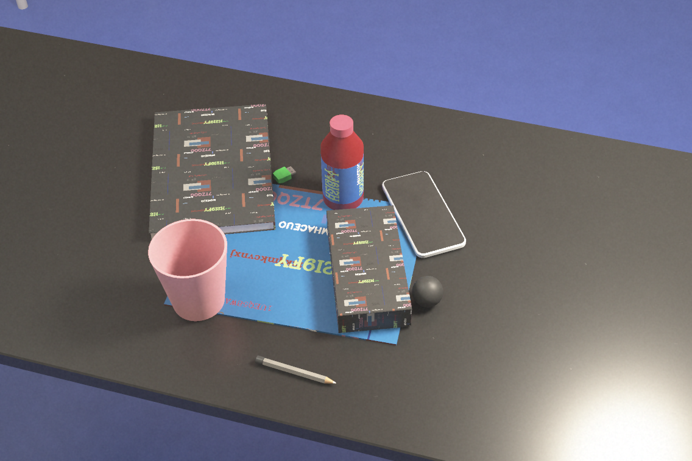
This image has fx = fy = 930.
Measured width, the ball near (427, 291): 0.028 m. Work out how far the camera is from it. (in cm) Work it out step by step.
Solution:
Actual span = 2.8 cm (from the question)
Opposite edges: (416, 280), (438, 302)
Span in the image = √((438 - 416)² + (302 - 280)²) = 31 px
Depth = focal length · actual span / span in the image = 930 · 2.8 / 31 = 84.0 cm
